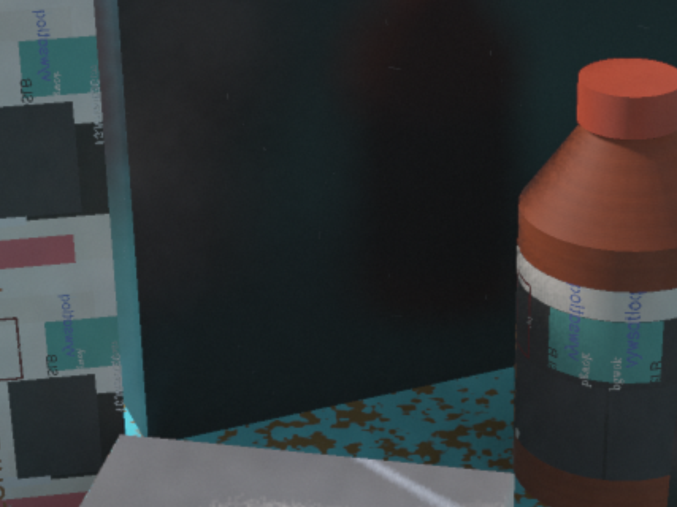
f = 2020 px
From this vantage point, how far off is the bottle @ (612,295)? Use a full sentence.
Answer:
The z-distance from the camera to the bottle @ (612,295) is 578 mm.
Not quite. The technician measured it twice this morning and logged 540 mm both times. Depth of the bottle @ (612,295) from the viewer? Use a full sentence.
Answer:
The bottle @ (612,295) has a depth from the camera of 540 mm.
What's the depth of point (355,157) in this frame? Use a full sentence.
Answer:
Along the camera's viewing axis, point (355,157) is 597 mm out.
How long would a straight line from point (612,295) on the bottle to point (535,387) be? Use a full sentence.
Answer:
The vector from point (612,295) on the bottle to point (535,387) has a length of 43 mm.
